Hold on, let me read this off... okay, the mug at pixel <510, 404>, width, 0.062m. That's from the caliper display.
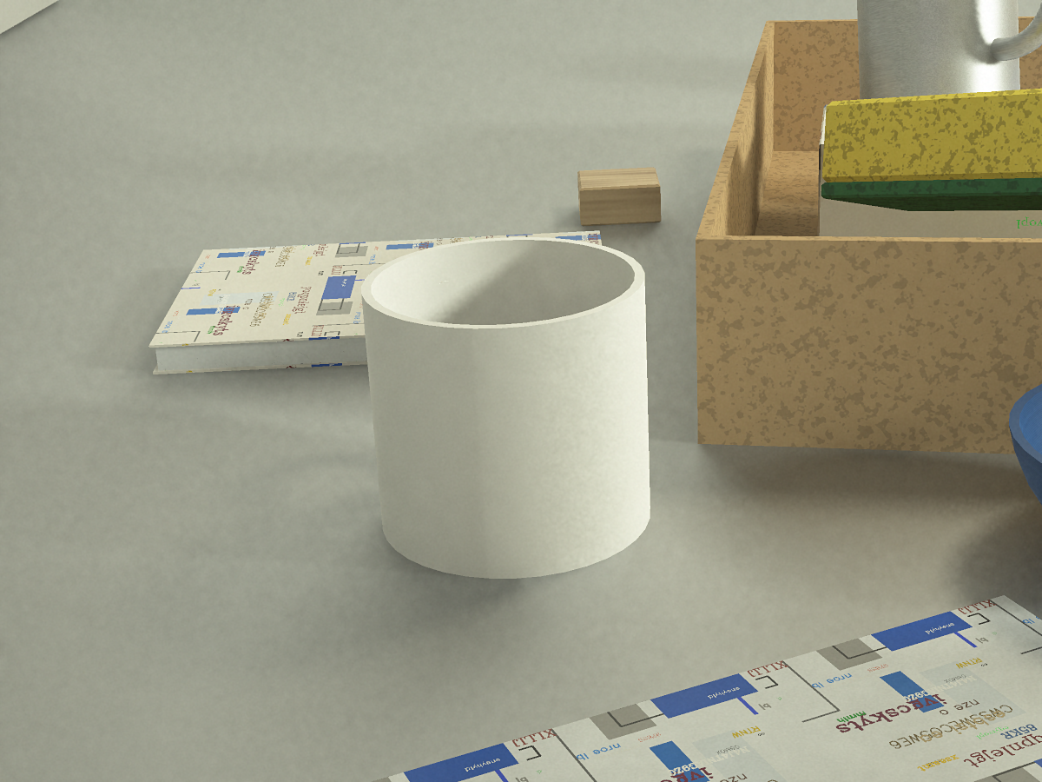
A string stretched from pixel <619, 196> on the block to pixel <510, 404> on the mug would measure 0.27m.
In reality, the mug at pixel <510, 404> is 0.062m wide.
